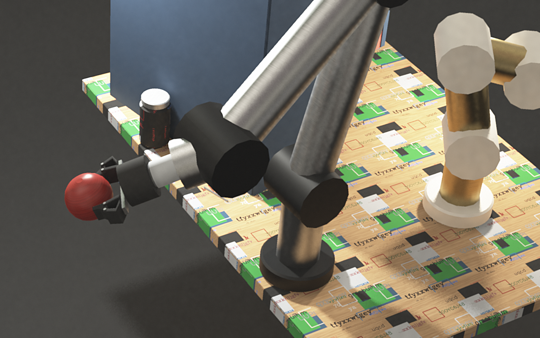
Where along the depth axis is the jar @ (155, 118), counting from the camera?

The jar @ (155, 118) sits about 2.73 meters away.

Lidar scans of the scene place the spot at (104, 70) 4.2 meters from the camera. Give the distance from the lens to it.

4.2 meters from the camera.

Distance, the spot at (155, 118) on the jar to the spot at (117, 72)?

I get 0.19 meters.

